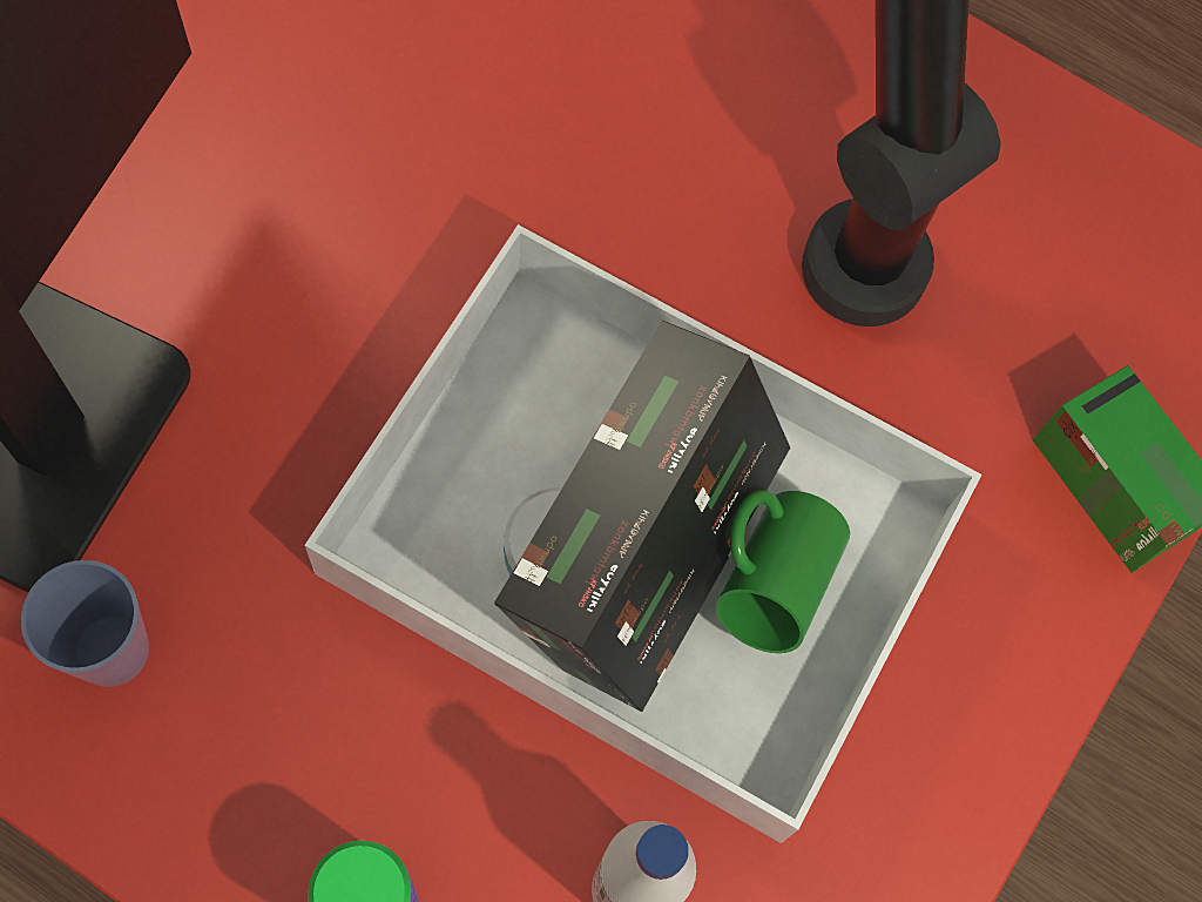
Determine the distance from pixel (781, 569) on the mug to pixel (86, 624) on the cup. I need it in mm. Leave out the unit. 512
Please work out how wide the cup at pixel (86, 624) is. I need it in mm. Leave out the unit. 89
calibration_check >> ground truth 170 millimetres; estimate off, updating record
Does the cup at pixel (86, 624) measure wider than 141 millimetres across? yep
